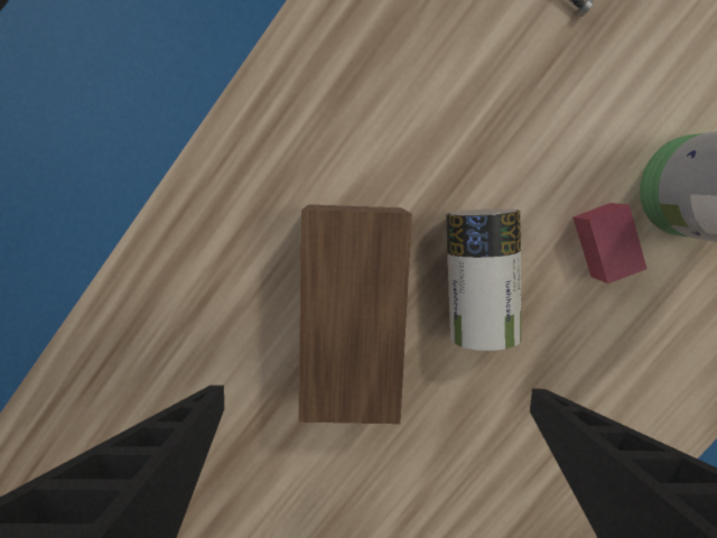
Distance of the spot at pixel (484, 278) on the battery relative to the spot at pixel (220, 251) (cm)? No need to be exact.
13
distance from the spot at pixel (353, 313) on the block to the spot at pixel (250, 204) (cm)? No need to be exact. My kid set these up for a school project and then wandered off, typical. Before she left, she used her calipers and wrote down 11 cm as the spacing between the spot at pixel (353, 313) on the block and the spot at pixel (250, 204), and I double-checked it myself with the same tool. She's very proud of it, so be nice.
11
